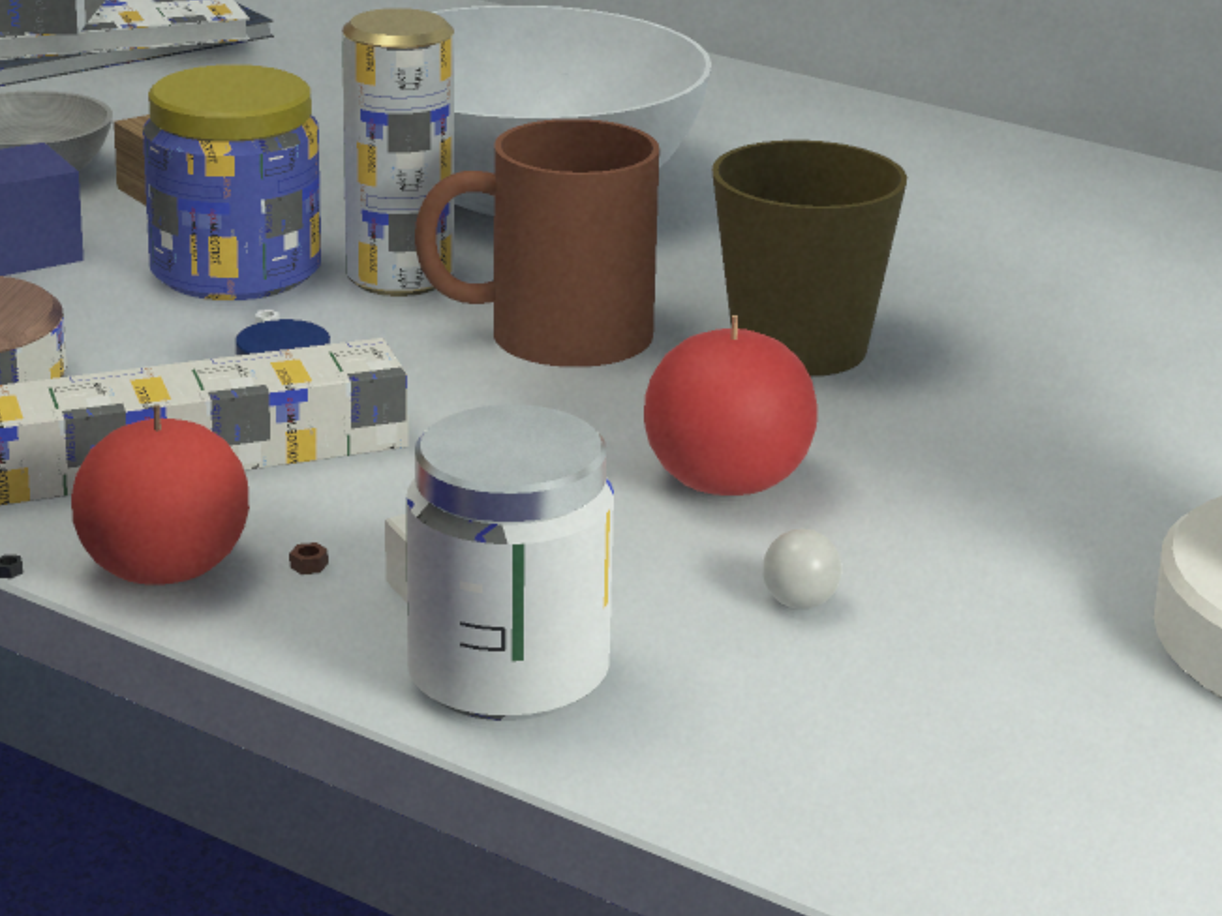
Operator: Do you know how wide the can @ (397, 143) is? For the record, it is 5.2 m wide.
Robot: That 5.2 m doesn't fit this picture. I'd estimate 5.2 centimeters.
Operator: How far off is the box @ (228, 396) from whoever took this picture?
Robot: ~102.8 centimeters.
